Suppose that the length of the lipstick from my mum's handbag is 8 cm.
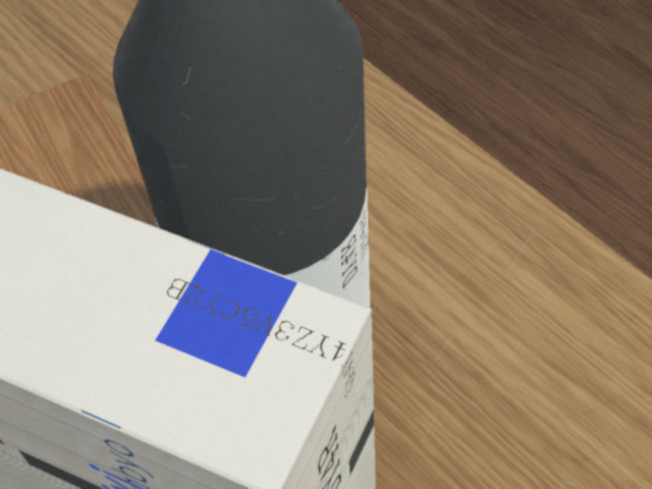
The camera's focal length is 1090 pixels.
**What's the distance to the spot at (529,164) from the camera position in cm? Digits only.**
146.1

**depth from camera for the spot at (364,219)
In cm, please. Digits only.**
44.7

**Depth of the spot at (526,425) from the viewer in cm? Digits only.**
55.2

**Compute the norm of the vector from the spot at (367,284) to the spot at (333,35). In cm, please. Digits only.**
15.9

